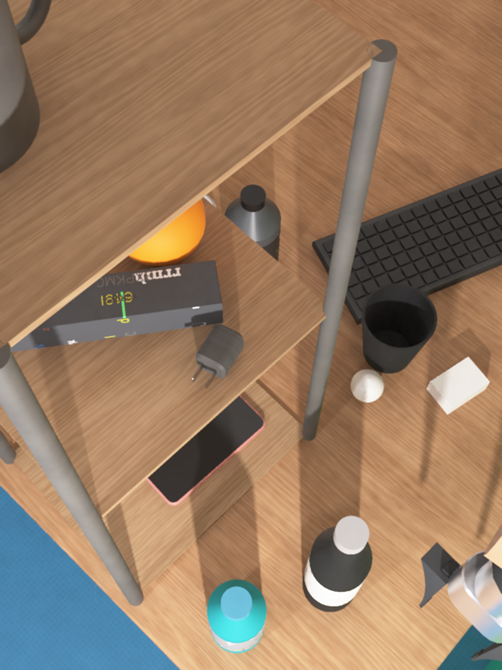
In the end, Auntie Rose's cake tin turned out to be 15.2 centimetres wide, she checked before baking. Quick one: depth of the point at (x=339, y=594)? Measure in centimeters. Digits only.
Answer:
87.6
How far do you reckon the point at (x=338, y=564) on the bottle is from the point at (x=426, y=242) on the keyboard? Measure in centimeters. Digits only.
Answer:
50.6
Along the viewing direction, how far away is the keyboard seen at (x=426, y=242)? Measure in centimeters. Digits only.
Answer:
116.9
